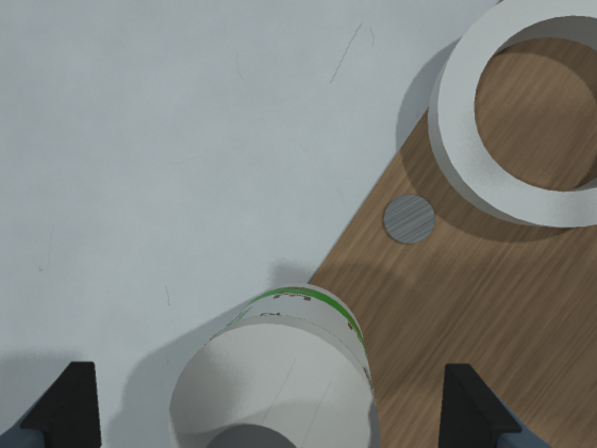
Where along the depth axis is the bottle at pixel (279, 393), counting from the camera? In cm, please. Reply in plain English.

The bottle at pixel (279, 393) has a depth from the camera of 12.8 cm.

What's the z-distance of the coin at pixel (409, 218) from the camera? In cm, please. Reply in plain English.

Relative to the camera, the coin at pixel (409, 218) sits at a depth of 23.6 cm.

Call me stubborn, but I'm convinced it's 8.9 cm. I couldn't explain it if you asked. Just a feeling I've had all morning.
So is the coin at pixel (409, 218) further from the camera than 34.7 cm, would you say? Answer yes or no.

No.

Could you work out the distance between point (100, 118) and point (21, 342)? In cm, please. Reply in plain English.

Measured point to point, point (100, 118) and point (21, 342) are 14 cm apart.

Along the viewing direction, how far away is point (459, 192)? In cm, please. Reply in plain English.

Seen from the camera, point (459, 192) lies at a depth of 23.4 cm.

